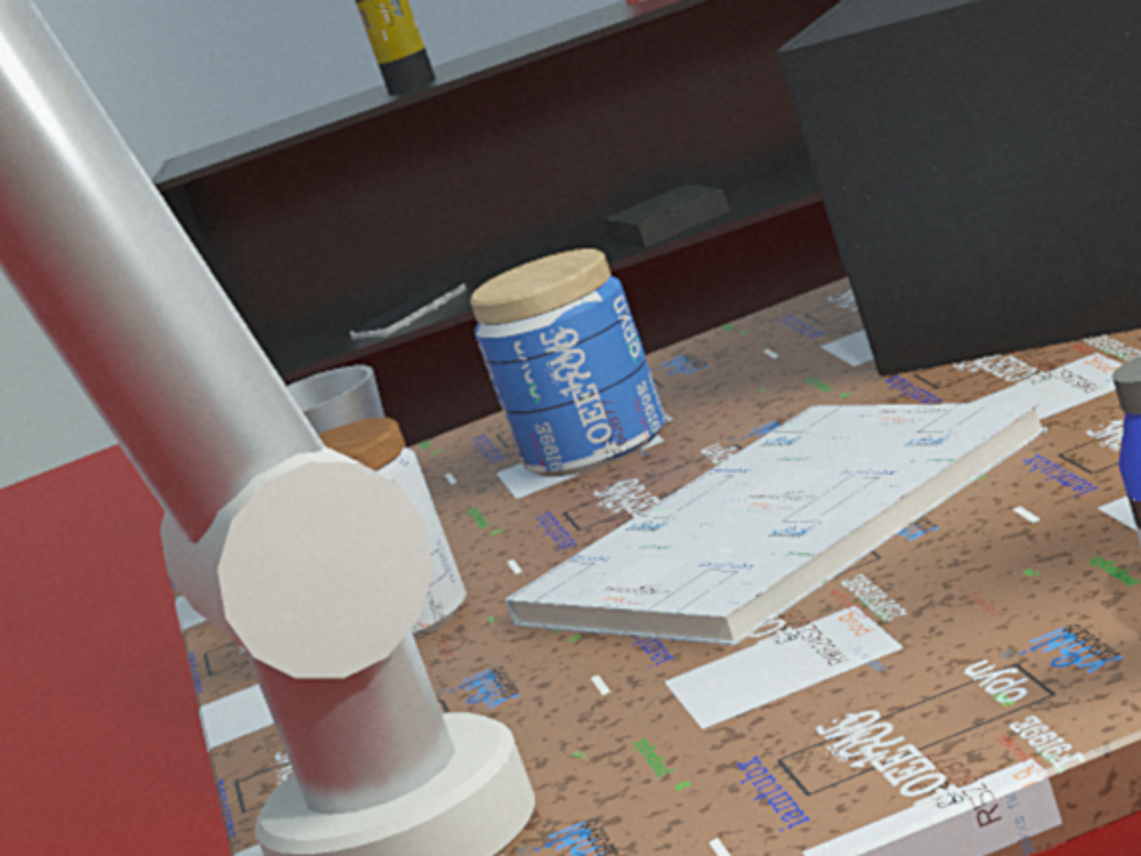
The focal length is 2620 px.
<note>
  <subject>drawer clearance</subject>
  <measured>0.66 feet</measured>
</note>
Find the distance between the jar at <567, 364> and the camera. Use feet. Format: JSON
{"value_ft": 4.8}
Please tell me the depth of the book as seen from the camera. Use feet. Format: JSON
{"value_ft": 4.1}
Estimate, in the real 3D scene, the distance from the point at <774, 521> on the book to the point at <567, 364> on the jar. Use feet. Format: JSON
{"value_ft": 0.8}
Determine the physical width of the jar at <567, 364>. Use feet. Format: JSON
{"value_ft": 0.3}
